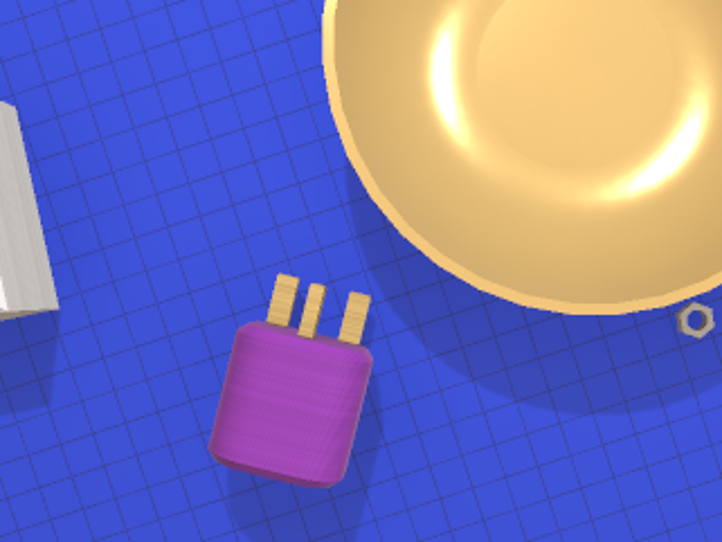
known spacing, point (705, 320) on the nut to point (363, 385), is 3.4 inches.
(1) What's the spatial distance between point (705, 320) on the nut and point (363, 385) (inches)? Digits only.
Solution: 3.4
